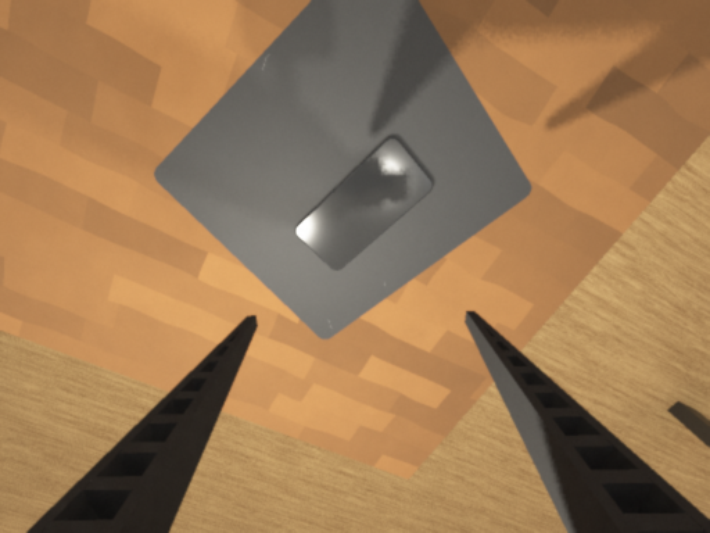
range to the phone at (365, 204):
331 mm
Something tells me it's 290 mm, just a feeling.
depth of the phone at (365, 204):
331 mm
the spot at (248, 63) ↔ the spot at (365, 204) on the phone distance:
165 mm
